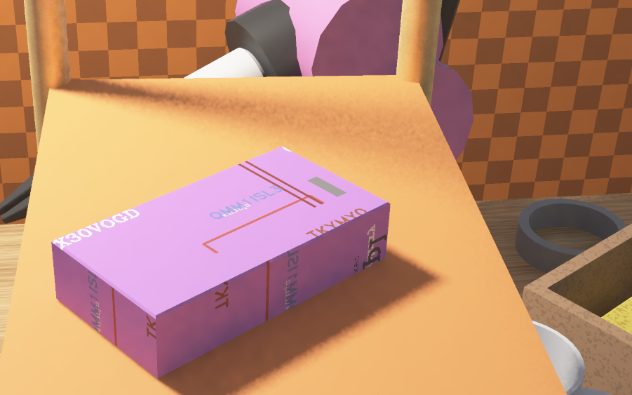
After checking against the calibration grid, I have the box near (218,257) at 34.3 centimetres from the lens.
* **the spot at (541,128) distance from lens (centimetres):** 100.8
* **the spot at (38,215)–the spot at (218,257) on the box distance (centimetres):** 9.2
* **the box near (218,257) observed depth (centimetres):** 34.3
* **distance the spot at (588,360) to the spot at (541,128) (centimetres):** 38.4
